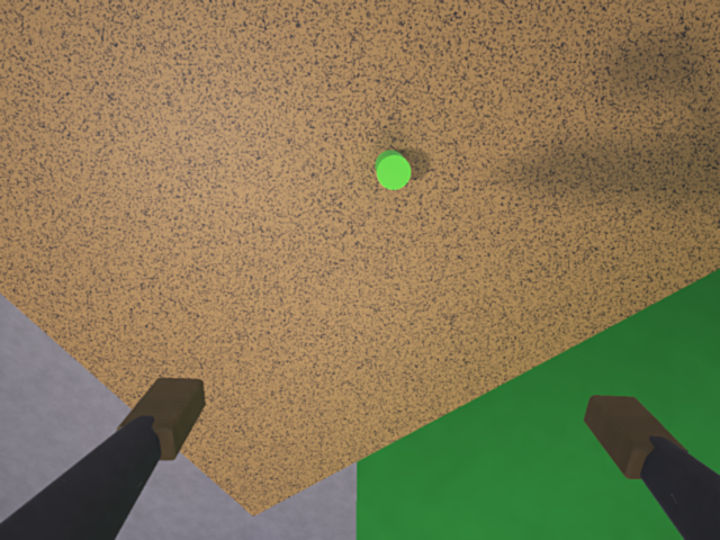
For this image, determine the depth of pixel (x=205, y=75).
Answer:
Approx. 335 millimeters.
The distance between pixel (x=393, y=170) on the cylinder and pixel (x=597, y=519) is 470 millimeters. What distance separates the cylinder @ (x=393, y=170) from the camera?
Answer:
Approx. 292 millimeters.
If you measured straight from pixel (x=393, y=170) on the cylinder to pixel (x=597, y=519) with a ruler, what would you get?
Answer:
470 millimeters.
